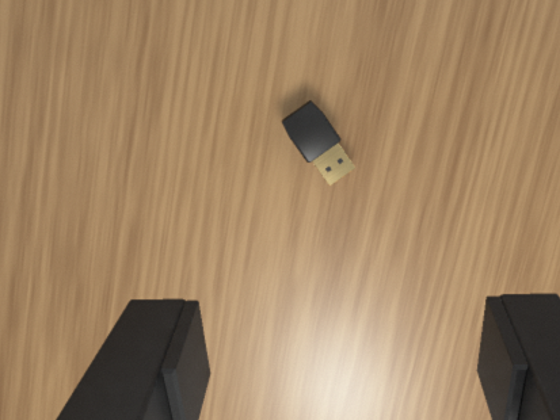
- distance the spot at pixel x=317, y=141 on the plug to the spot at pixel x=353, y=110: 0.02m
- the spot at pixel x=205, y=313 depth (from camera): 0.22m
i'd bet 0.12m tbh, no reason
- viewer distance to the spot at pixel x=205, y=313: 0.22m
